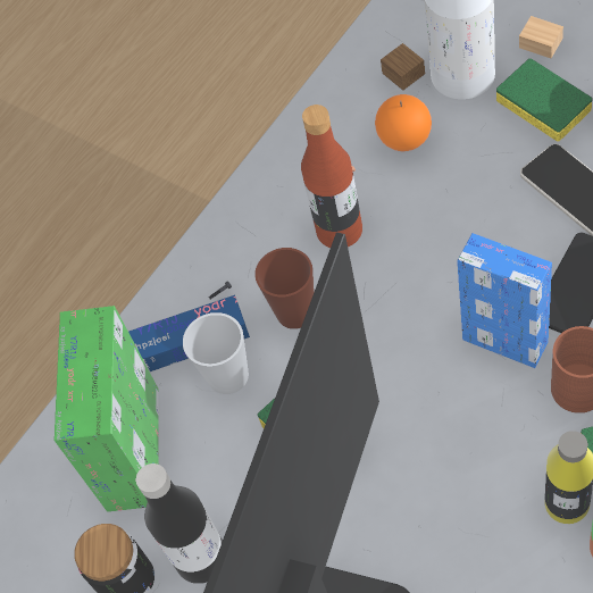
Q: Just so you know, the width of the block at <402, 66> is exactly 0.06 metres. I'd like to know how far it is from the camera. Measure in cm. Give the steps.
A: True size = 6.0 cm (from the question)
Opposite edges: (387, 78), (417, 55)
Apparent size = sqrt((417 - 387)^2 + (78 - 55)^2) = 38 px
Focal length: about 1300 px
Depth = focal length * true size / apparent size = 1300 * 6.0 / 38 = 205.3 cm
